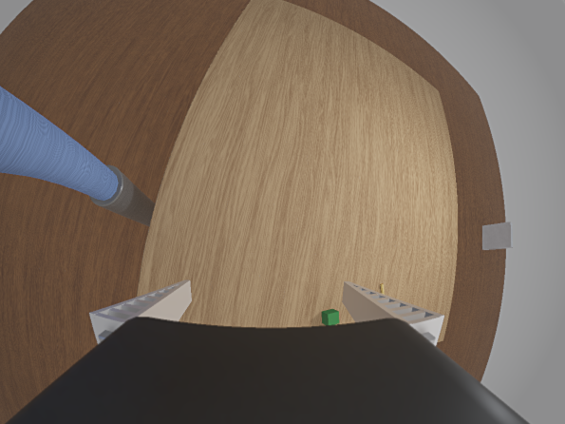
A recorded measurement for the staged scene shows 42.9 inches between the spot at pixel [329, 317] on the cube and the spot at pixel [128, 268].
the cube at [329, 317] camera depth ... 18.3 inches
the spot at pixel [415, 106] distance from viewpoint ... 30.6 inches
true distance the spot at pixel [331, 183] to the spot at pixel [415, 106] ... 24.7 inches
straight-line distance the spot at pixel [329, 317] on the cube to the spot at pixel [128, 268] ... 42.9 inches
